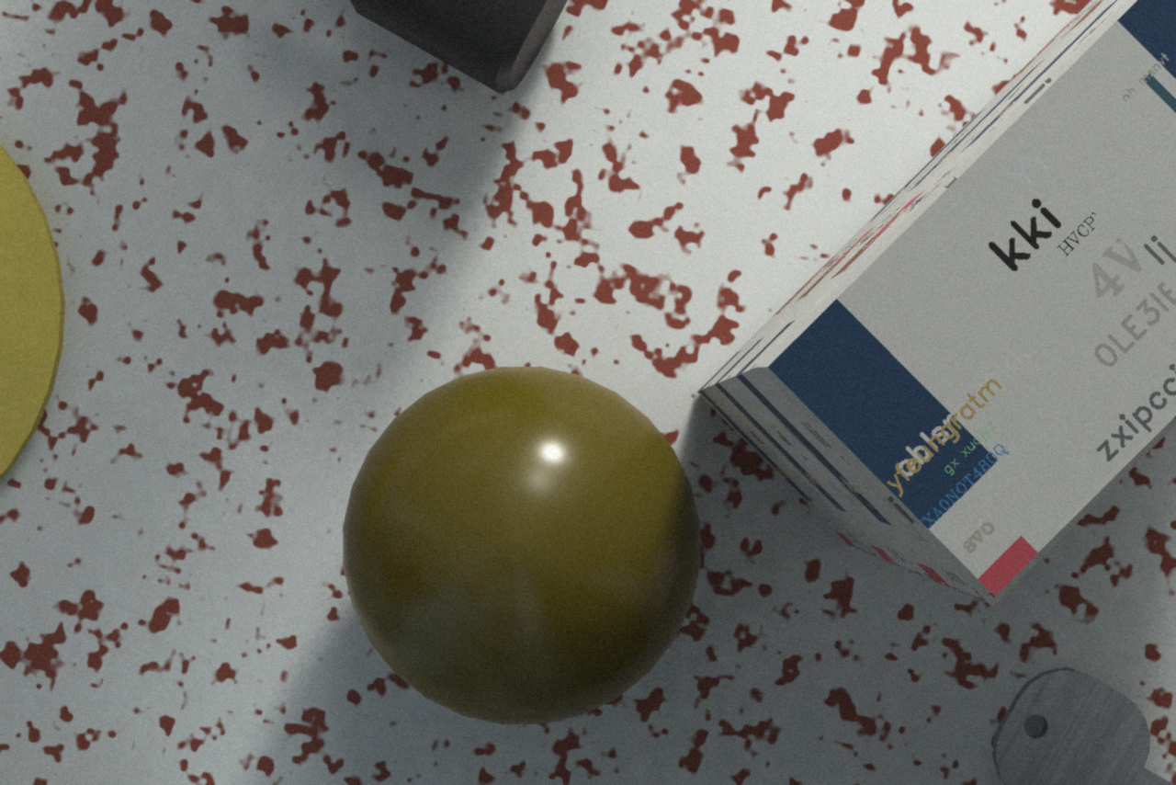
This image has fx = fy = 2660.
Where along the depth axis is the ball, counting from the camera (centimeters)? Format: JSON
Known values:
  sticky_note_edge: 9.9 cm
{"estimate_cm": 39.1}
